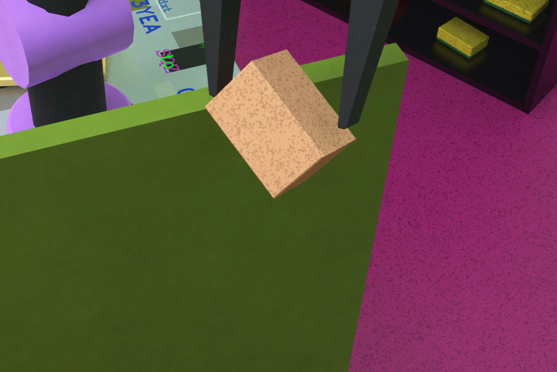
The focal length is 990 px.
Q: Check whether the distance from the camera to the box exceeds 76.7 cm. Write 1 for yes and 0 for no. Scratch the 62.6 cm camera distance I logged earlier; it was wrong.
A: 0
